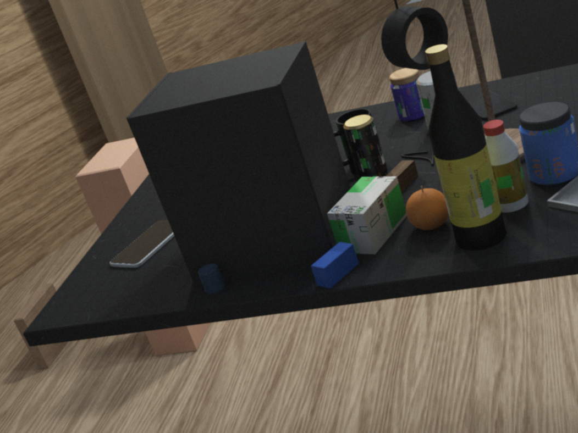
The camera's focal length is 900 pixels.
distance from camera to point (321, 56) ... 5.25 m
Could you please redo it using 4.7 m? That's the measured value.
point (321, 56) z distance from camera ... 4.7 m
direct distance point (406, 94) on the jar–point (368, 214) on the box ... 0.45 m
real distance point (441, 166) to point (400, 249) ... 0.15 m
